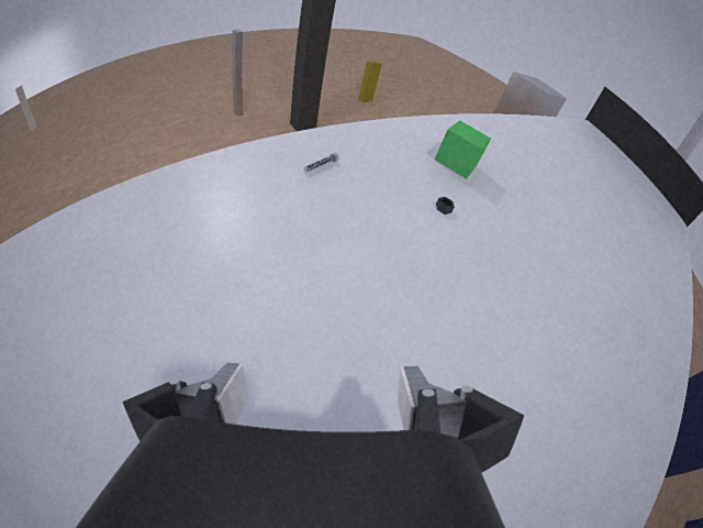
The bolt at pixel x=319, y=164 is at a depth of 11 inches.
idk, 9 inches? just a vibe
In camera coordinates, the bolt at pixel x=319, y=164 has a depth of 11 inches.
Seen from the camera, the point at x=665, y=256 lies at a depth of 15 inches.
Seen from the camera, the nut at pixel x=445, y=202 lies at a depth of 11 inches.
